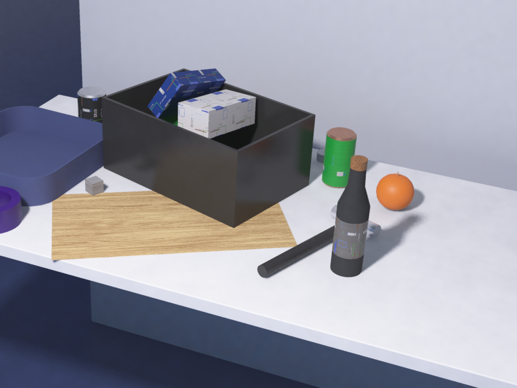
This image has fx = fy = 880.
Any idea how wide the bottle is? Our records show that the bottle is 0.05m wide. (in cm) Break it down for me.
Real size: about 5.0 cm, as given
So the width is 5.0 cm.
